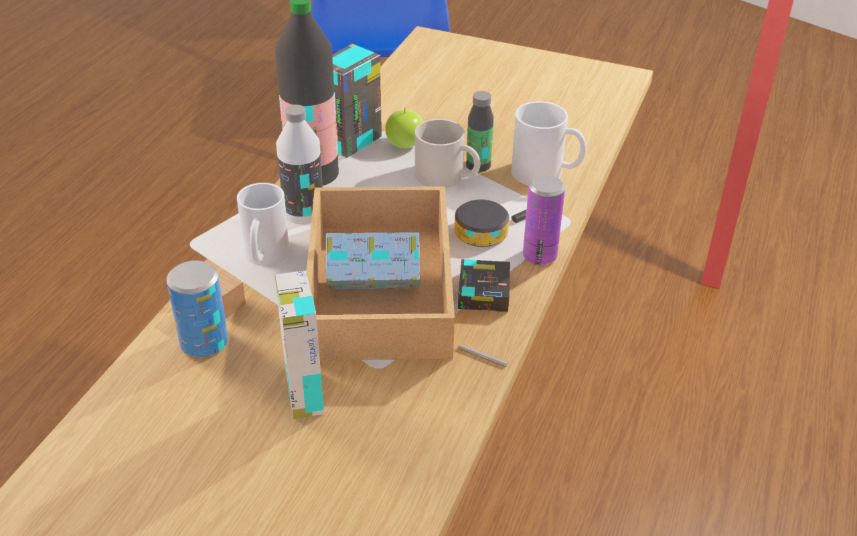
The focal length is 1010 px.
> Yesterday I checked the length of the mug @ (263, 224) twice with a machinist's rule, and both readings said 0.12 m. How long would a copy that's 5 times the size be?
0.6 m
